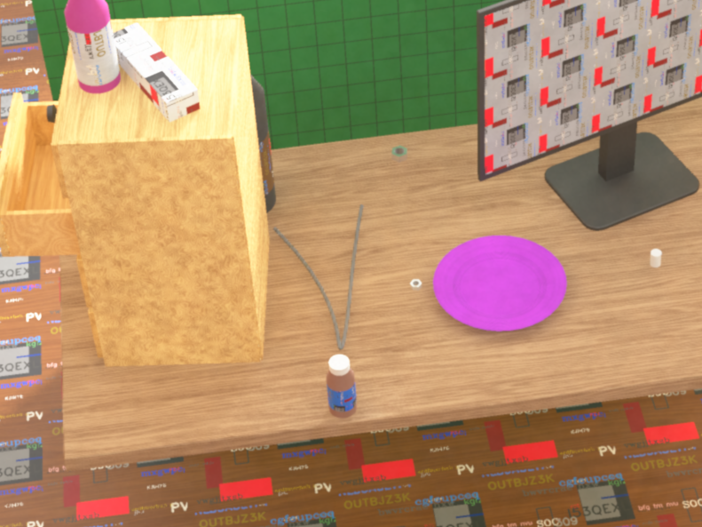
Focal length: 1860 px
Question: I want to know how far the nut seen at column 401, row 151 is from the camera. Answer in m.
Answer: 3.22 metres

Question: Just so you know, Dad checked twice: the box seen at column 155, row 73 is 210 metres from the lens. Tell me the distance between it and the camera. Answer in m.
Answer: 210 metres can't be right. It looks like about 2.62 metres.

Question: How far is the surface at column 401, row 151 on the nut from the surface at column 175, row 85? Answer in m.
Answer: 0.7 metres

